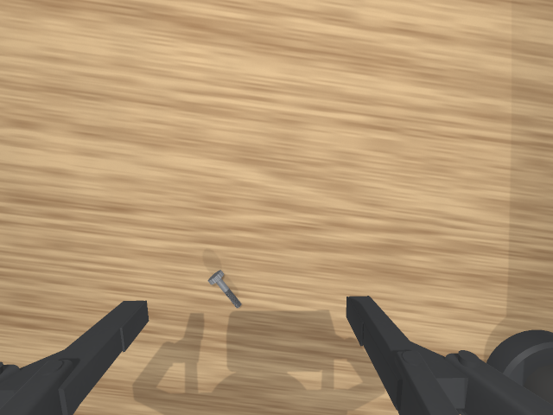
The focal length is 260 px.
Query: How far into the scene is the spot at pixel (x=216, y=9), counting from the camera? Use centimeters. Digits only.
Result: 20.1
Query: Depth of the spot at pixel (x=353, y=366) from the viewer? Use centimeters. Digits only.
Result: 25.2
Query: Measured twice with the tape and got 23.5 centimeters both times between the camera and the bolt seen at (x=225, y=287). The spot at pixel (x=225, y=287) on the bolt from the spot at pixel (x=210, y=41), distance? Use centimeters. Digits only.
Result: 21.1
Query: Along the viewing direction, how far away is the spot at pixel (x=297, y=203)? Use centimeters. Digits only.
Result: 23.3
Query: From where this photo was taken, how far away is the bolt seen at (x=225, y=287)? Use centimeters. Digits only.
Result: 23.5
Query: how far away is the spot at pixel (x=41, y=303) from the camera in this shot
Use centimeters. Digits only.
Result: 24.7
